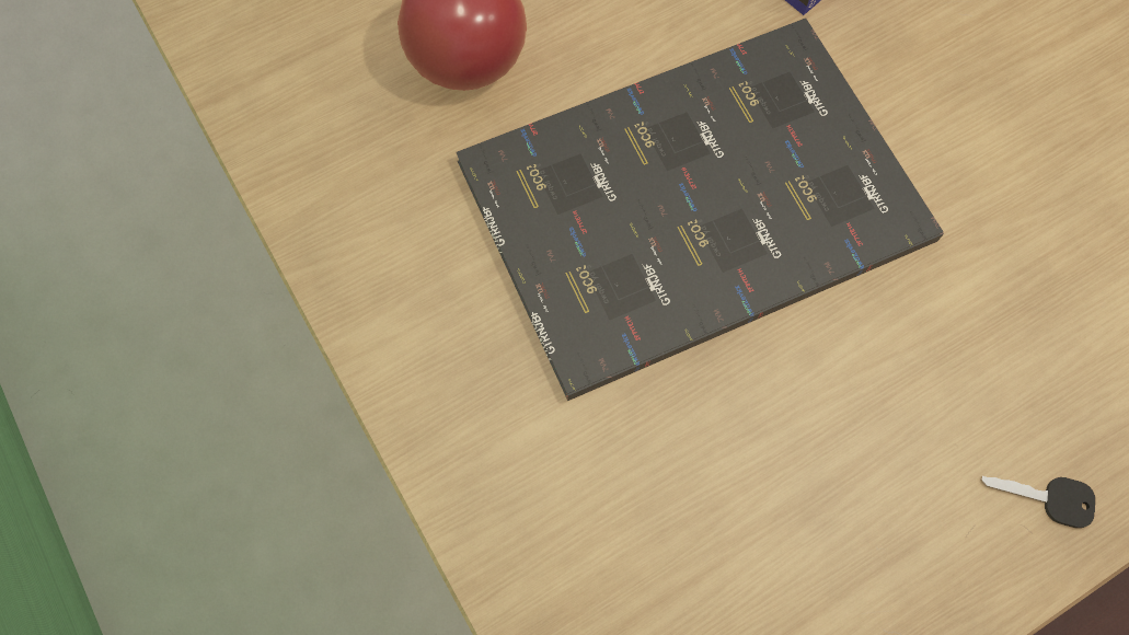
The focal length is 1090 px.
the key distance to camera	568 mm.
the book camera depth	627 mm.
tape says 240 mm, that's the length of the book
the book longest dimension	240 mm.
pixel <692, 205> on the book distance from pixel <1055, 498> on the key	251 mm.
